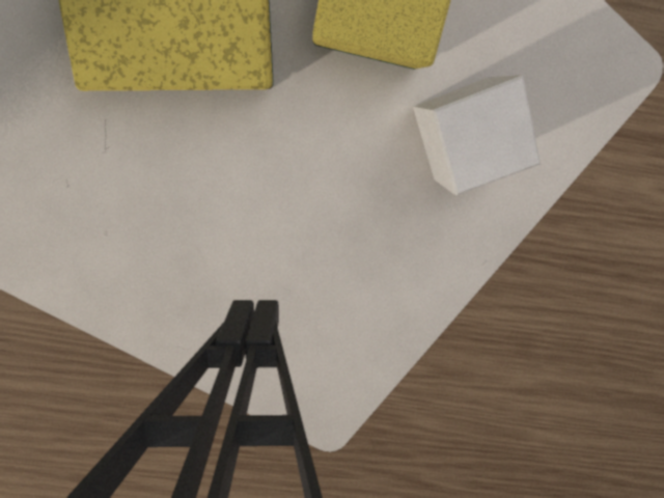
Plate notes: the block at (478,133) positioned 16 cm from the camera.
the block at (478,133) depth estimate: 16 cm.
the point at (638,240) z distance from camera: 21 cm.
